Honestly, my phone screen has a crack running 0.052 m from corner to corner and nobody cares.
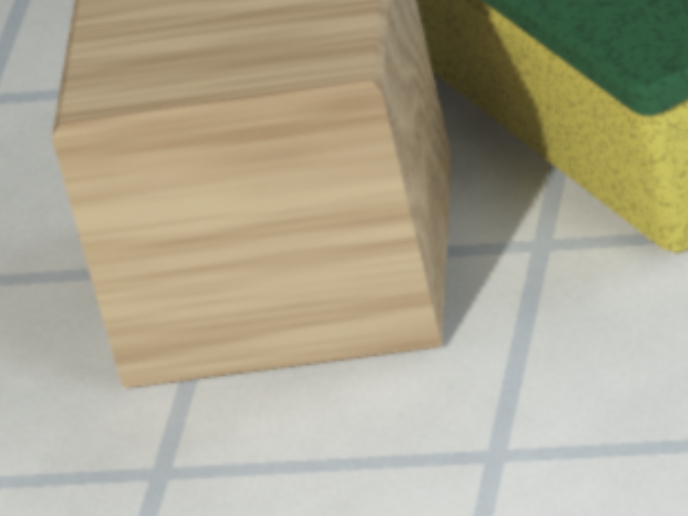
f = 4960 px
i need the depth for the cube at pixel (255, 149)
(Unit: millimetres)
Approx. 768 millimeters
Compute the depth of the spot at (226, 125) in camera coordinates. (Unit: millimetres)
Approx. 766 millimeters
